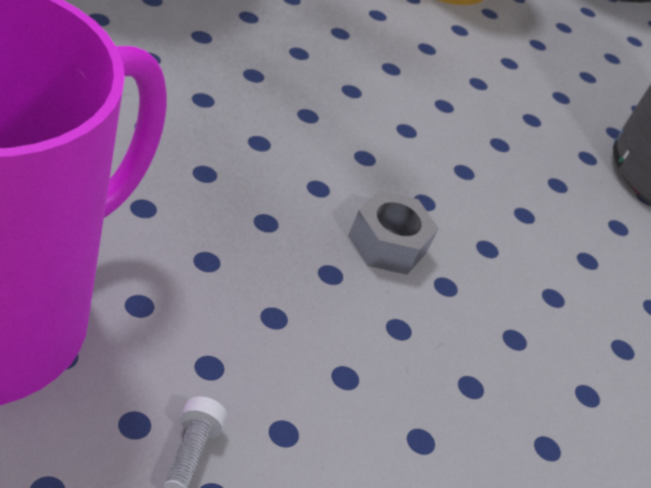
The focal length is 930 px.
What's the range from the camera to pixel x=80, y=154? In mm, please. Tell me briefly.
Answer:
Around 253 millimeters.
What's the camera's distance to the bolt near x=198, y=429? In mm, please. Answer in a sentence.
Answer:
The camera is 315 millimeters from the bolt near x=198, y=429.
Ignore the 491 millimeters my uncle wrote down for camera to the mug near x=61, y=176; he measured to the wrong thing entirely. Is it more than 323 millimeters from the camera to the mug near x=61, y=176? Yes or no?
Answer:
no
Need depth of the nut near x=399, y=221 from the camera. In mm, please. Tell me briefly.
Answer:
About 423 millimeters from the camera.
